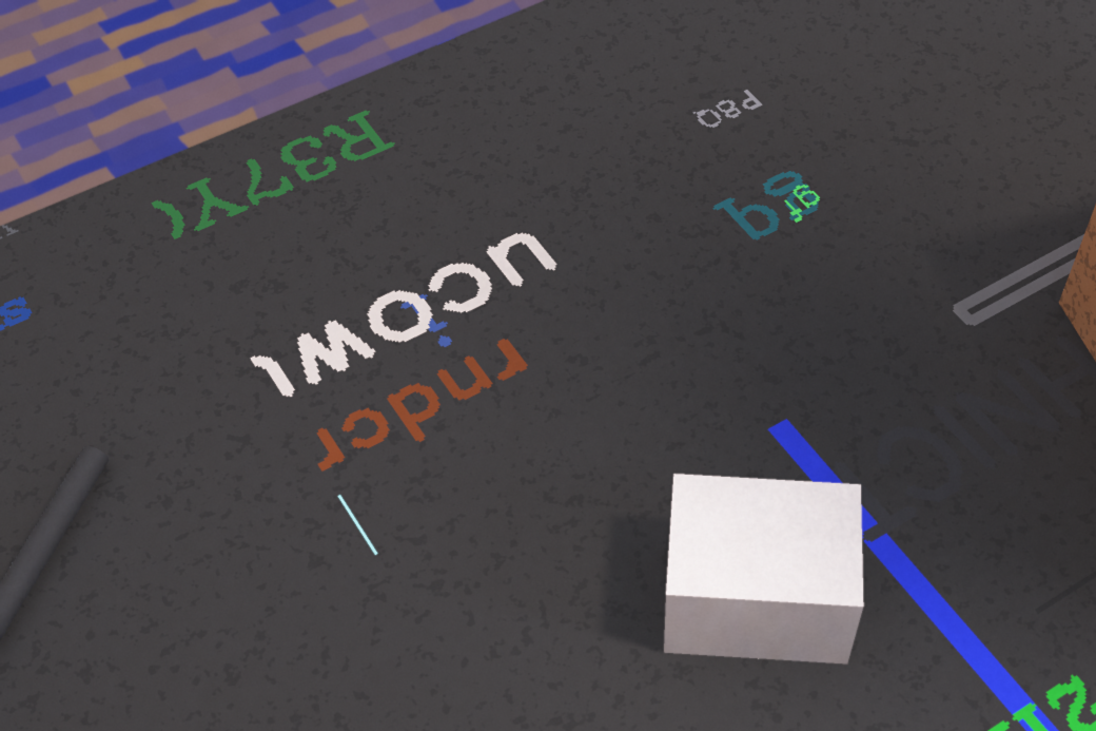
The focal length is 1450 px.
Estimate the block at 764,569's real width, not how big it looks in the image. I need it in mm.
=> 38 millimeters
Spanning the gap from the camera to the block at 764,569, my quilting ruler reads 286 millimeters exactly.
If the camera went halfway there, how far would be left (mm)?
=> 143 millimeters
